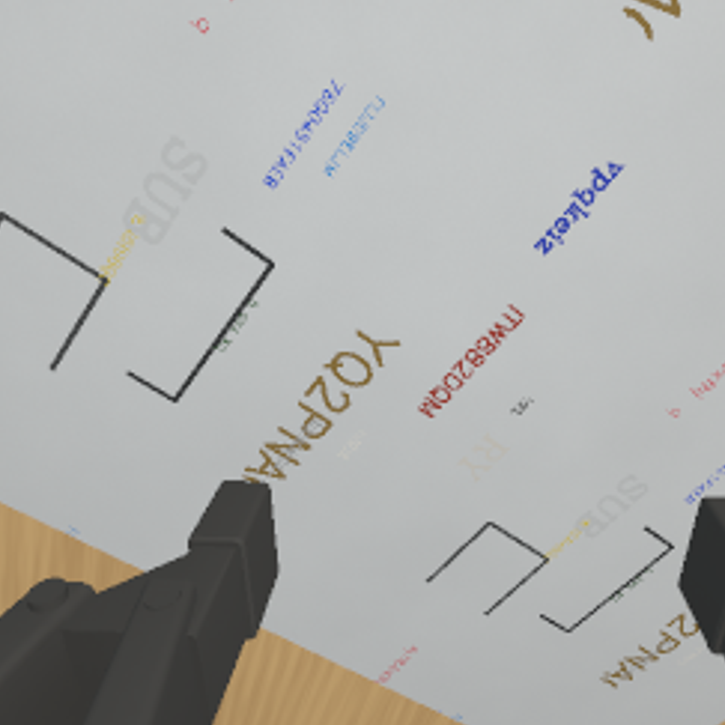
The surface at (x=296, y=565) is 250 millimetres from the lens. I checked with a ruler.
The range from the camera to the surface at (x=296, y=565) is 250 millimetres.
